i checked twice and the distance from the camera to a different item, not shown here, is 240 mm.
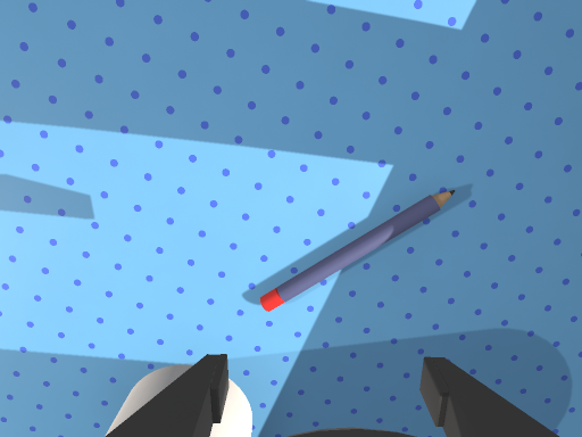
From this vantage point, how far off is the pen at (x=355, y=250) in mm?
About 215 mm.

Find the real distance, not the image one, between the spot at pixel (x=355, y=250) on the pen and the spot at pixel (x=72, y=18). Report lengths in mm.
My estimate is 198 mm.

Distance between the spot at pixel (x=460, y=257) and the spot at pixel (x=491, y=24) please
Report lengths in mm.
Looks like 132 mm.

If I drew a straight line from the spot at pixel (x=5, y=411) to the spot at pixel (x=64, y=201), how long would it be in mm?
That's roughly 163 mm.

